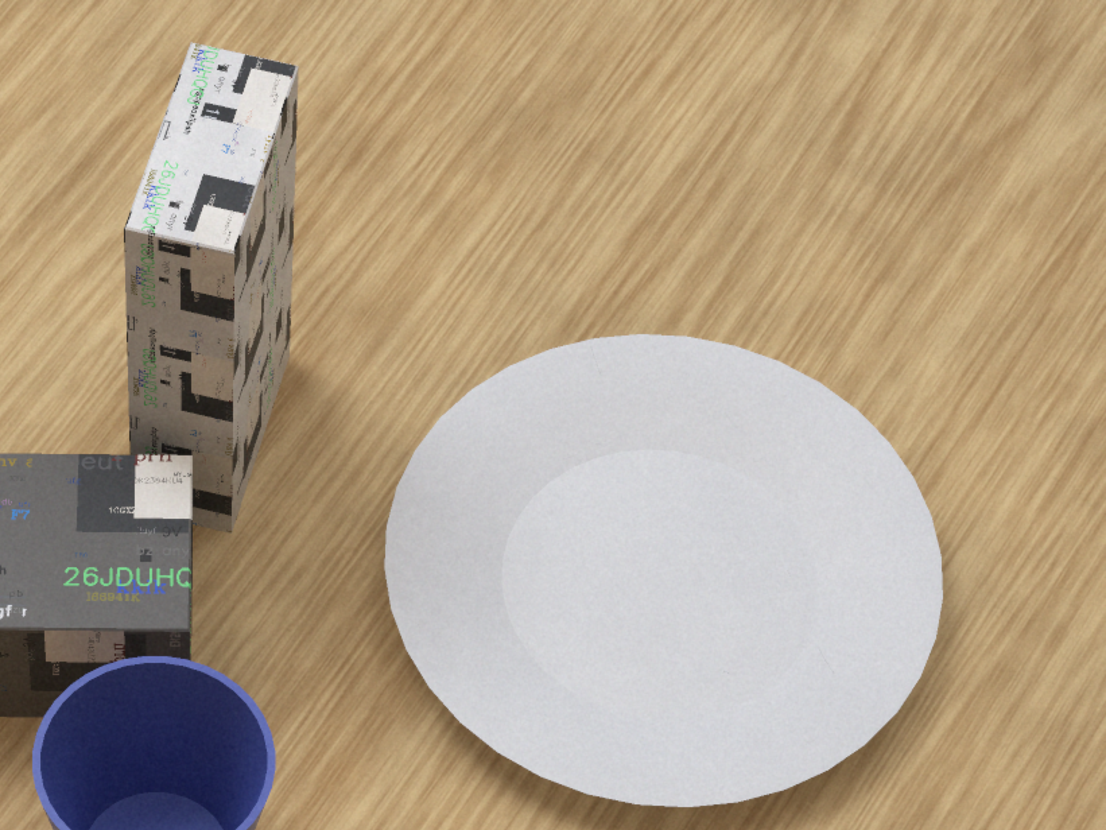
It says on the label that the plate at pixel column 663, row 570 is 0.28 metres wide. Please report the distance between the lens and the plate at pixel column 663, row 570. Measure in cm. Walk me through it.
Actual span = 28.0 cm (your figure)
Opposite edges: (390, 516), (937, 625)
Span in the image = sqrt((937 - 390)^2 + (625 - 516)^2) = 558 px
Focal length: about 4100 px
Depth = focal length * actual span / span in the image = 4100 * 28.0 / 558 = 205.7 cm
